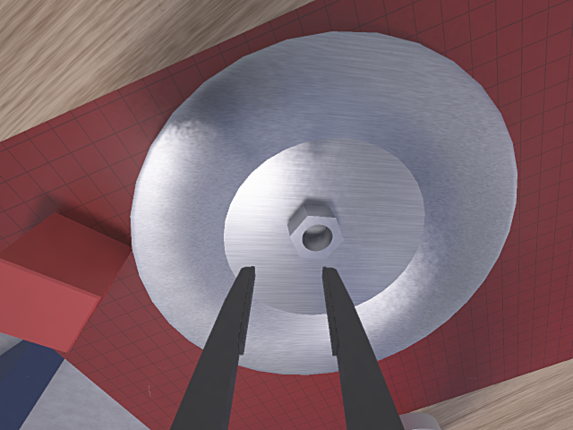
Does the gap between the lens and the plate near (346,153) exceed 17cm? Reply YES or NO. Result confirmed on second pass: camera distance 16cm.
NO
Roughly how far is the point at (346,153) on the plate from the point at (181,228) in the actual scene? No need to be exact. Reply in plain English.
Straight line: 10cm.
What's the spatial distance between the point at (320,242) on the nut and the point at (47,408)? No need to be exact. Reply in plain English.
162cm
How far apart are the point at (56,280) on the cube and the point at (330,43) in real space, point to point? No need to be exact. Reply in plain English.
Straight line: 16cm.
